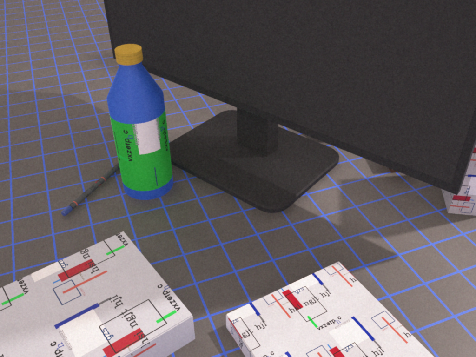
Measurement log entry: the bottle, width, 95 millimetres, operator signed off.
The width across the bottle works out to 95 millimetres.
